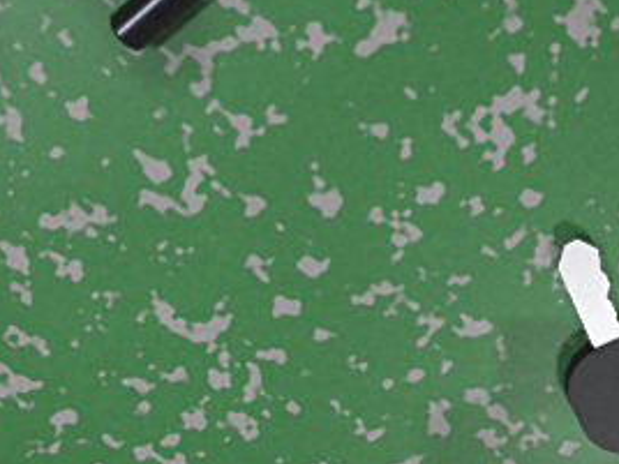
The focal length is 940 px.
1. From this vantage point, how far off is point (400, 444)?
~15.9 centimeters
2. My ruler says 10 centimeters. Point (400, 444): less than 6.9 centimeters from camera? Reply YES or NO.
NO
